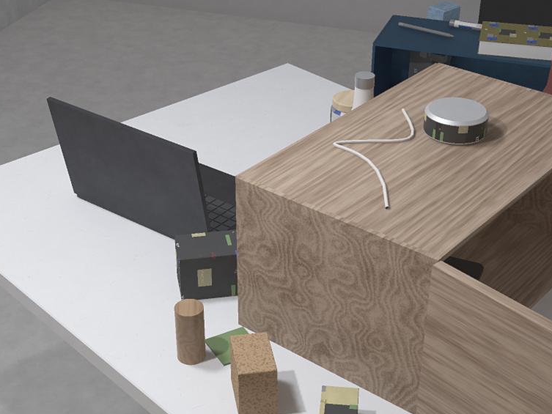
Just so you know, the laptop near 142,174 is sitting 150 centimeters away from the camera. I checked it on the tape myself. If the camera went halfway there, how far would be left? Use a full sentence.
Going by the figure you gave, it's 75 centimeters.

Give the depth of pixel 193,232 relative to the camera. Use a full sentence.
The depth of pixel 193,232 is 150.3 centimeters.

